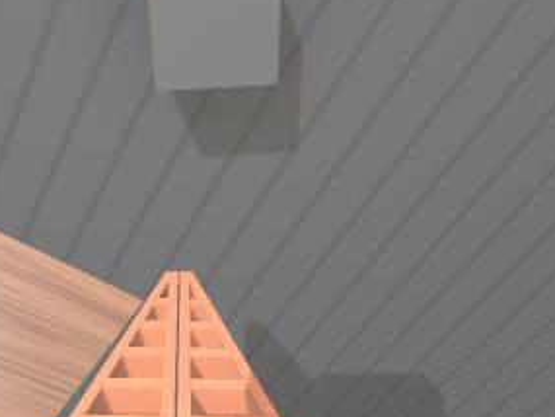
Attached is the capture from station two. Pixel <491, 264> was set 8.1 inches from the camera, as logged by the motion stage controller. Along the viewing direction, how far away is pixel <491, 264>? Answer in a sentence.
The z-distance from the camera to pixel <491, 264> is 8.1 inches.
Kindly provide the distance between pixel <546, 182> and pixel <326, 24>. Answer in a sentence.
Going straight from pixel <546, 182> to pixel <326, 24> covers 3.8 inches.
